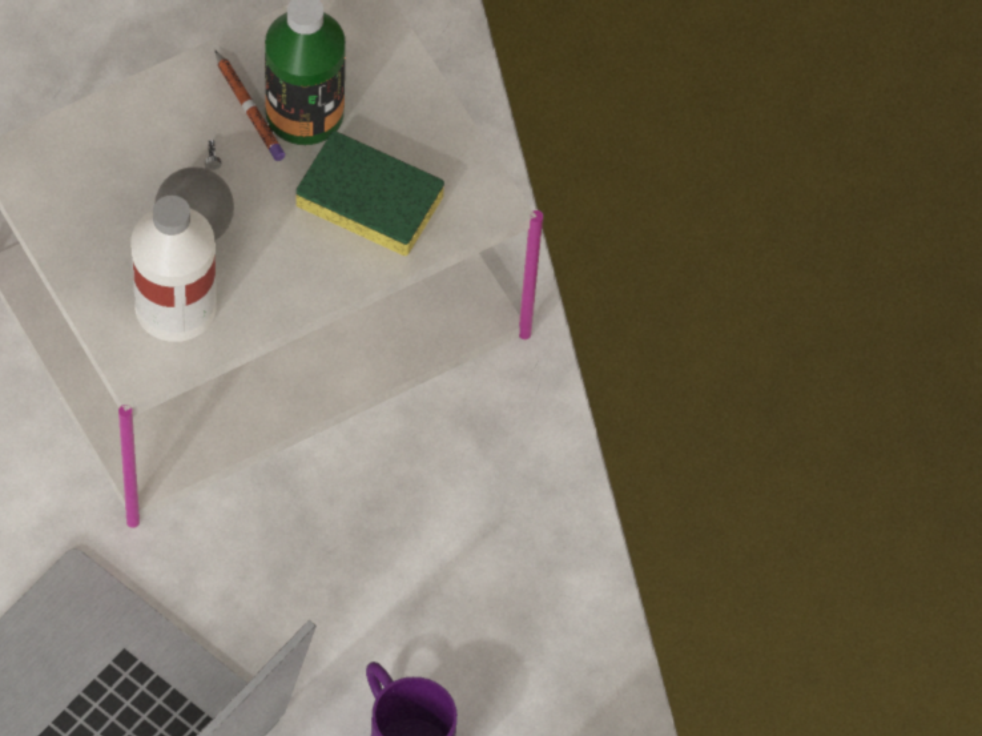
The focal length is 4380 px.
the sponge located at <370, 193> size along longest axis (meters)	0.11
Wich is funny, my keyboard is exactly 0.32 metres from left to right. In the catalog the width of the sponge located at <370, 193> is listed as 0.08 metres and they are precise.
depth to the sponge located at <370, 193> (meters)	3.96
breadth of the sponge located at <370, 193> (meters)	0.08
